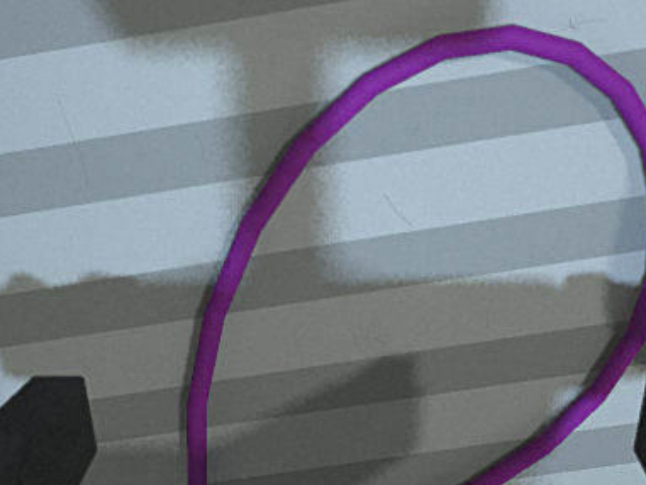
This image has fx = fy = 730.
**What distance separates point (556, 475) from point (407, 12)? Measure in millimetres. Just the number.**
133

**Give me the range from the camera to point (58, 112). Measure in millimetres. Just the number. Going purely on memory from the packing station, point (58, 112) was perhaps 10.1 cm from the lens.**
158

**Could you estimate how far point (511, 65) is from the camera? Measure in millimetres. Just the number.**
149

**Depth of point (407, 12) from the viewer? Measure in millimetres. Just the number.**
146

